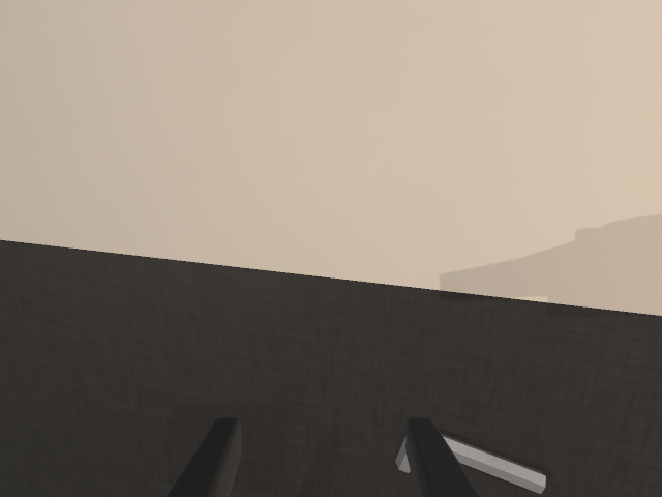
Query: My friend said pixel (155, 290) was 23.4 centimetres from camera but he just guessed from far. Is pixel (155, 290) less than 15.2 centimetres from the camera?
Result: No.
